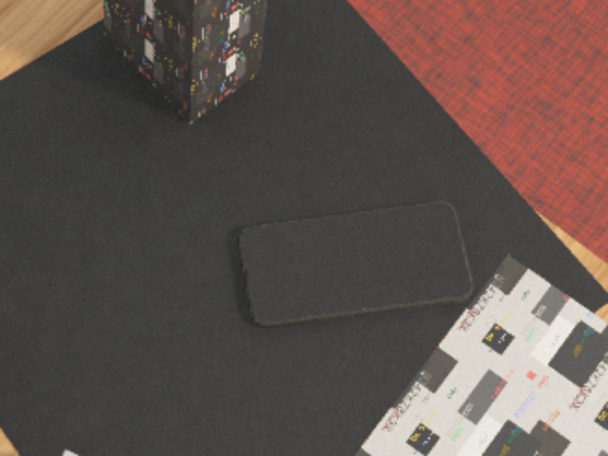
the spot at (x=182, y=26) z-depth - 40.7 in
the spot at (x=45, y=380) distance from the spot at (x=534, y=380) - 12.1 in
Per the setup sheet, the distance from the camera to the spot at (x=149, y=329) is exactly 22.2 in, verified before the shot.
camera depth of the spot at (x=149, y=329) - 22.2 in
